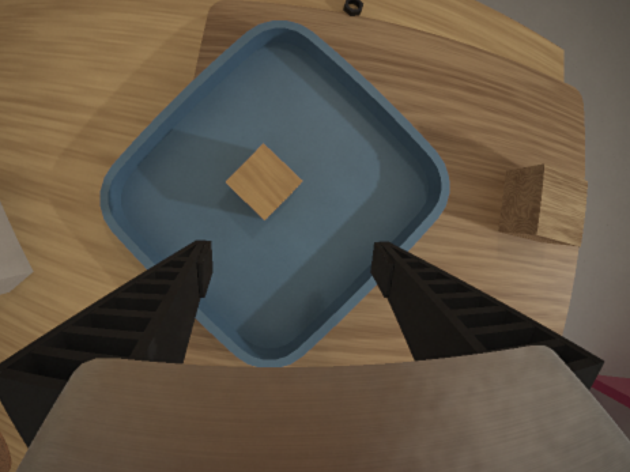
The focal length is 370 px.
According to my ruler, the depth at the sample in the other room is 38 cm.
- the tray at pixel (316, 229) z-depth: 23 cm
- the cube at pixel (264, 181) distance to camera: 20 cm
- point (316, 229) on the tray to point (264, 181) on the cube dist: 5 cm
